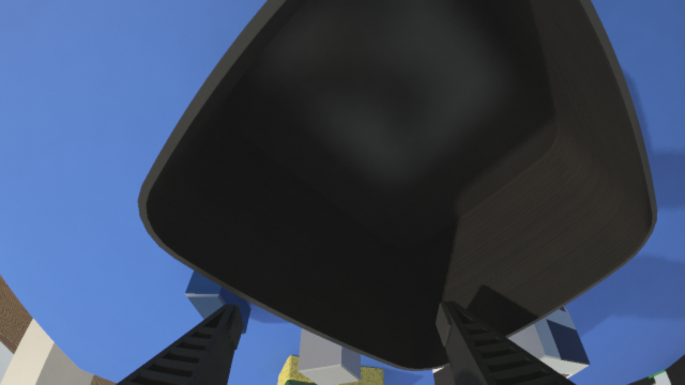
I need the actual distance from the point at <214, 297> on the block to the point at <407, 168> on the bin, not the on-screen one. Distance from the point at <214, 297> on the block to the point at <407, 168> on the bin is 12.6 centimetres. 12.6 centimetres
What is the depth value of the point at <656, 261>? 19.9 centimetres
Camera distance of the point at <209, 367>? 8 centimetres
